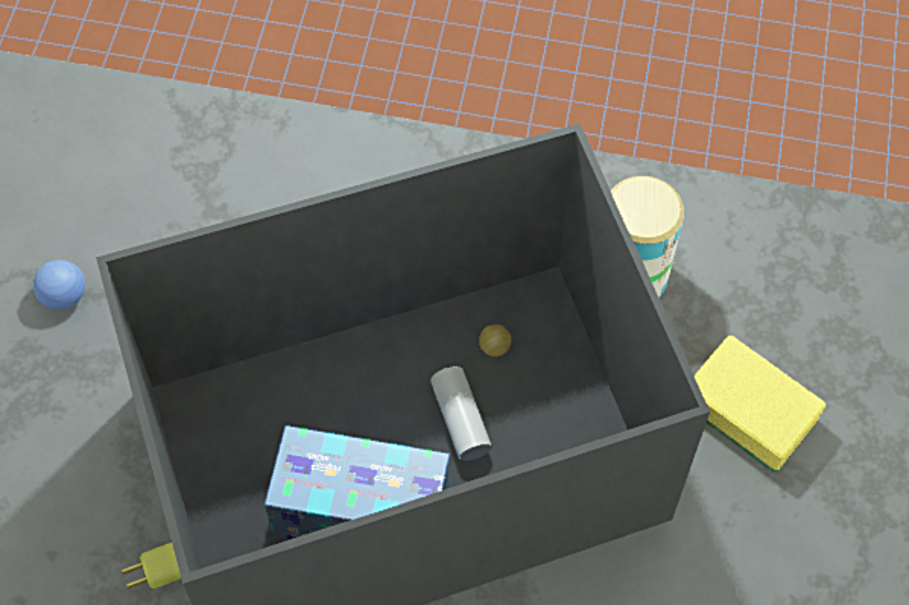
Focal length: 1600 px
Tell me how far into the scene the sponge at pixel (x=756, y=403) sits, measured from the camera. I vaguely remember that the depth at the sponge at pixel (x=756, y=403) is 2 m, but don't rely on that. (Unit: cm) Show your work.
Actual size: about 7.3 cm
Edges: (727, 438), (777, 369)
Size in pixels = sqrt((777 - 727)^2 + (438 - 369)^2) = 85 px
Distance from the camera = focal length * actual size / size in pixels = 1600 * 7.3 / 85 = 137.4 cm
